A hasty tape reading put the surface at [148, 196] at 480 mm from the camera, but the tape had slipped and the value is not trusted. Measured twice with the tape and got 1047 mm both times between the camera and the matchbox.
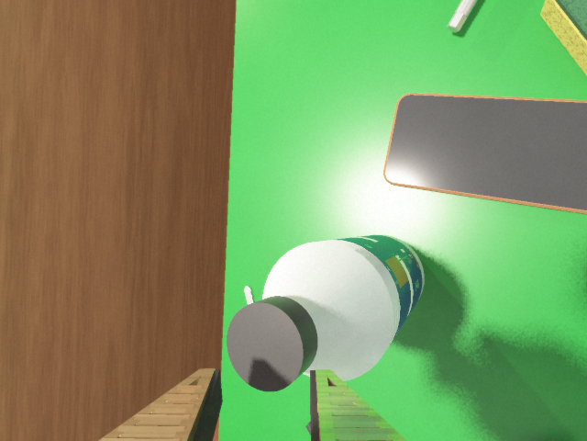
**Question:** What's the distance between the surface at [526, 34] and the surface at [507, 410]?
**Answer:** about 261 mm

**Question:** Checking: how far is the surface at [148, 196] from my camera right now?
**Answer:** about 630 mm

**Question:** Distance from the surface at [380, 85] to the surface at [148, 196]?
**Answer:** about 465 mm

